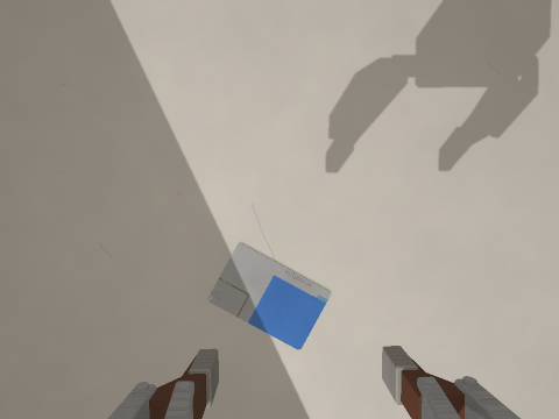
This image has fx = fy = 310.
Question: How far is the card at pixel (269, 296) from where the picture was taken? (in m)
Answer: 0.247 m.

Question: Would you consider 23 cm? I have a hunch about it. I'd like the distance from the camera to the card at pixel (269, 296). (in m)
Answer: 0.247 m.

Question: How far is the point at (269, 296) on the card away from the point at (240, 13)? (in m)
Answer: 0.229 m.

